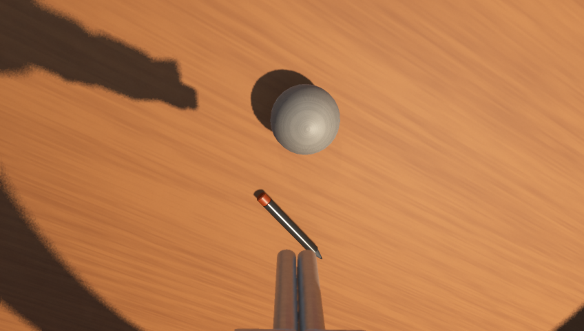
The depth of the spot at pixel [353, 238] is 32.1 cm.
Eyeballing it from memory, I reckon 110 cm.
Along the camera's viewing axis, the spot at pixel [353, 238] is 32.1 cm out.
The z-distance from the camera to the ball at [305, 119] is 21.2 cm.
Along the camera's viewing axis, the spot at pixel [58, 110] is 25.8 cm out.
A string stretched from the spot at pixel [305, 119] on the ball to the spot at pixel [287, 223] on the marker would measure 12.7 cm.
